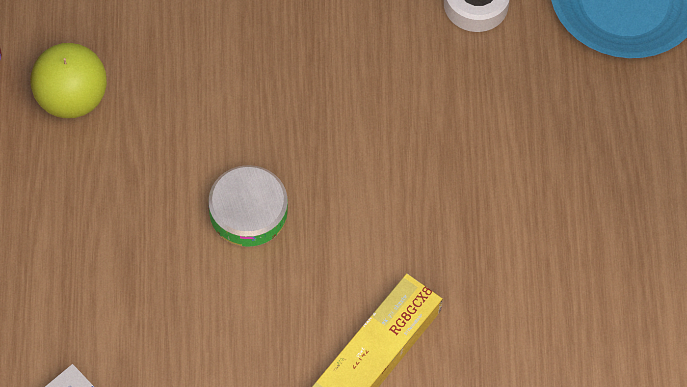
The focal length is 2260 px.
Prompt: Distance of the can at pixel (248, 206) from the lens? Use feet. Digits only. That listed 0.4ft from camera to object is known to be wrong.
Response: 8

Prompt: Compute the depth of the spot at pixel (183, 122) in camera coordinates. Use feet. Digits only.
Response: 8.2

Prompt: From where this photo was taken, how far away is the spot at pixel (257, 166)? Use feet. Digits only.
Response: 8.1

